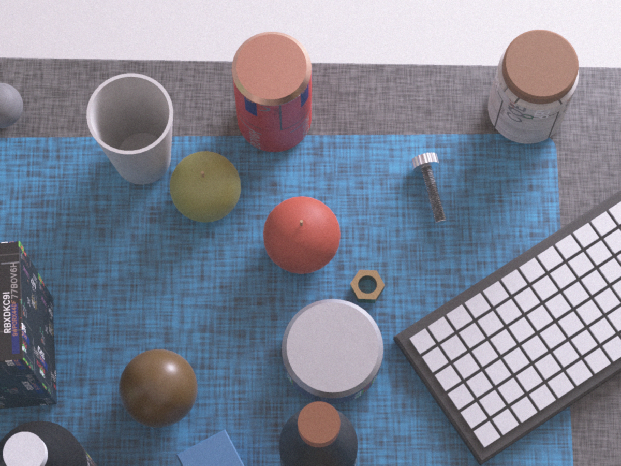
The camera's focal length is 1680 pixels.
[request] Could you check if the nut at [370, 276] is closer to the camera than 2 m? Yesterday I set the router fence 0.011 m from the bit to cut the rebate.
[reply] Yep
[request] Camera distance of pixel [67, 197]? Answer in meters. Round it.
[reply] That's 1.5 m.
